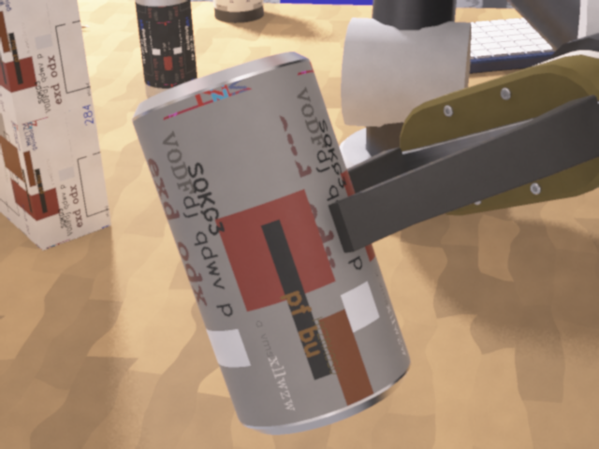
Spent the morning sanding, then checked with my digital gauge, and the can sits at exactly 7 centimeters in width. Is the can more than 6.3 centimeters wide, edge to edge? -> Yes
